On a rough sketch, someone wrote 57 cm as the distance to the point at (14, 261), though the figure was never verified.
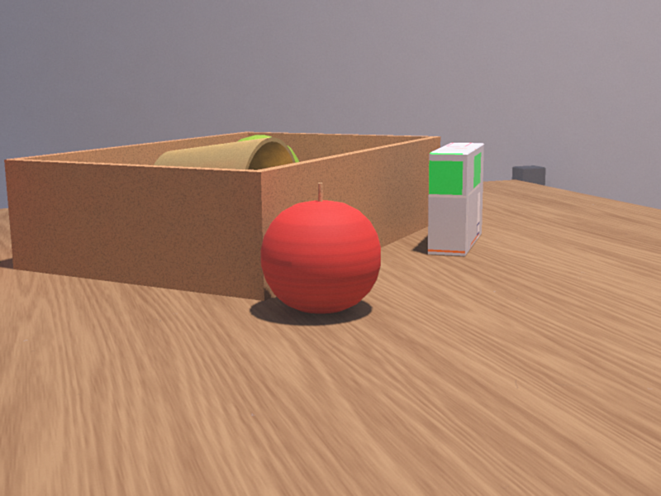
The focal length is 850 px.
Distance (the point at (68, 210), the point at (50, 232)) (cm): 2
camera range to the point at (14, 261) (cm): 58
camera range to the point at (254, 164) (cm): 65
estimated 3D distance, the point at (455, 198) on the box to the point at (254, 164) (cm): 16
